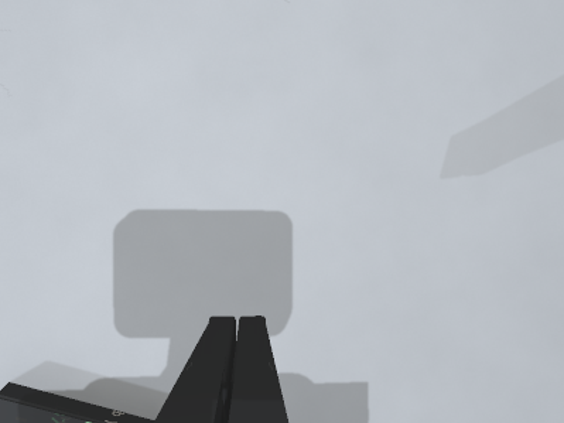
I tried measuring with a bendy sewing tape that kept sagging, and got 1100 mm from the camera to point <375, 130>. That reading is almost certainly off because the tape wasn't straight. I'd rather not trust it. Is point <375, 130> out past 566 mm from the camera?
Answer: No
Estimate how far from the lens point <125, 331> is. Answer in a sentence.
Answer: I'd say 183 mm.
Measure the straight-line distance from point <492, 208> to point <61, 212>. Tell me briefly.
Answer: Somewhere around 195 mm.
